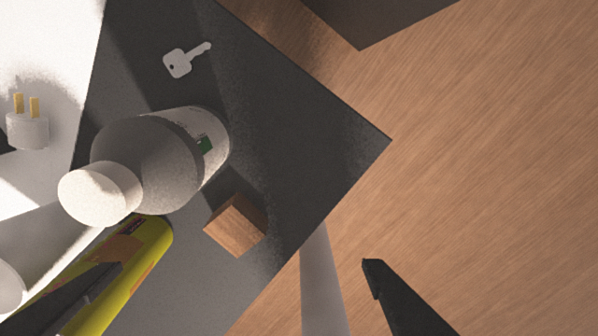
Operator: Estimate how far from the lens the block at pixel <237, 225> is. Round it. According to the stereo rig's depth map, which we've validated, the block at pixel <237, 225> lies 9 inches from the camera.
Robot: 9 inches
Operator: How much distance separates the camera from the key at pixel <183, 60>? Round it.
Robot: about 8 inches
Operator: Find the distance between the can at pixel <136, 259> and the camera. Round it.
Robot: about 8 inches
